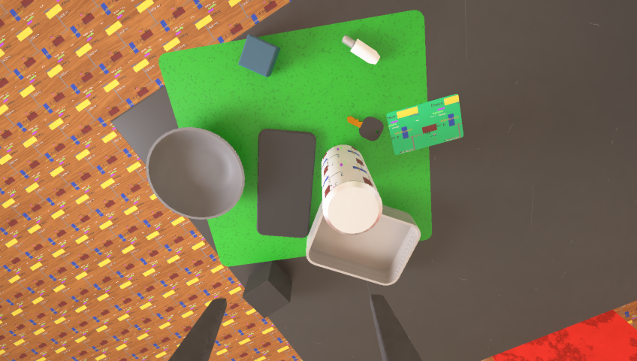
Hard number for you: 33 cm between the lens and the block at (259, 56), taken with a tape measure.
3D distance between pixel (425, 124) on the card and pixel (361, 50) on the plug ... 11.7 cm
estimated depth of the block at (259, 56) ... 33 cm
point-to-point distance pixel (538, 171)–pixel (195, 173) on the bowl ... 43.3 cm
